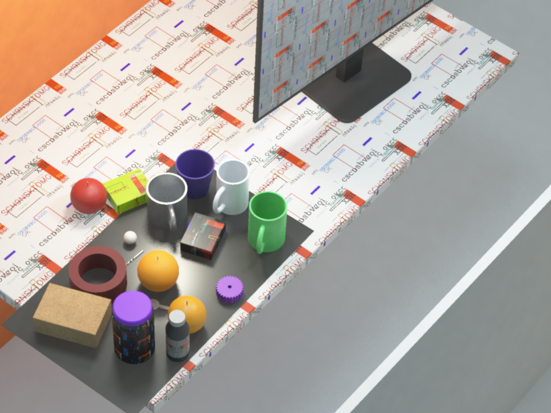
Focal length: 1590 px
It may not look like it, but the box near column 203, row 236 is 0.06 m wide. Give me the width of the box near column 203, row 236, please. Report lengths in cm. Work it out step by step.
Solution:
True span ~ 6.0 cm, as given
So the width is 6.0 cm.
